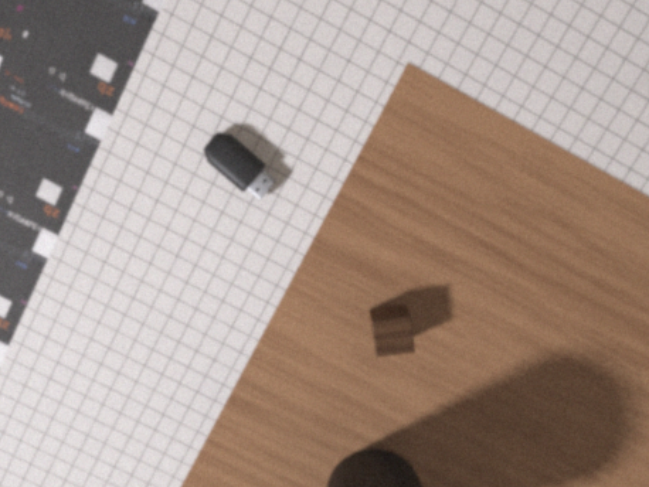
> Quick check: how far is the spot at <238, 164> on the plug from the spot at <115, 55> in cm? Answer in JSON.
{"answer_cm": 84.2}
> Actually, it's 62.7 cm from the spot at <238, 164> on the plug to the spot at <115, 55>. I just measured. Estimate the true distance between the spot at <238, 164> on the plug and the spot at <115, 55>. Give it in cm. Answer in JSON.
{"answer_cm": 62.7}
